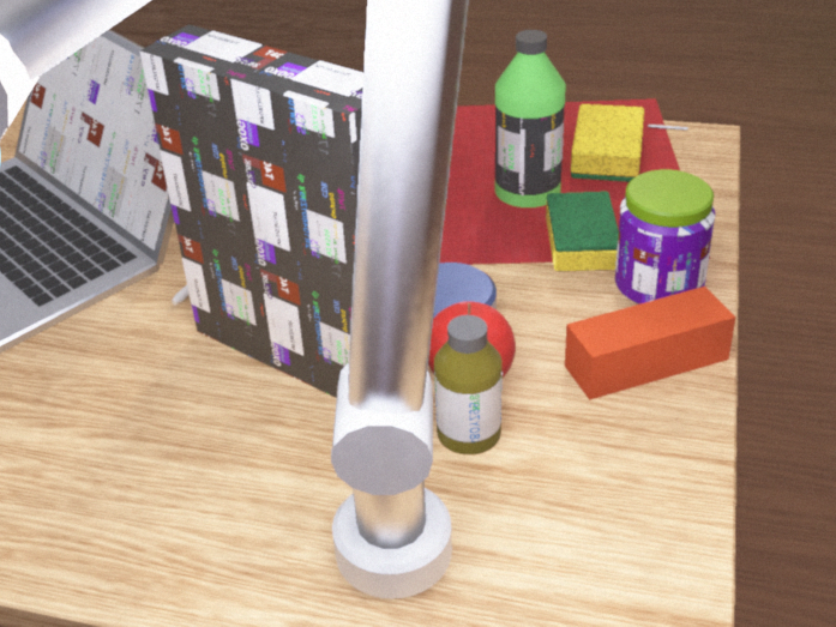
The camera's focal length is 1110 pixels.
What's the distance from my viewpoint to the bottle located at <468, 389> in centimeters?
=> 83.8
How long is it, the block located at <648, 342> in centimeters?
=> 14.5
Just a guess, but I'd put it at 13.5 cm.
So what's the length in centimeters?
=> 14.5
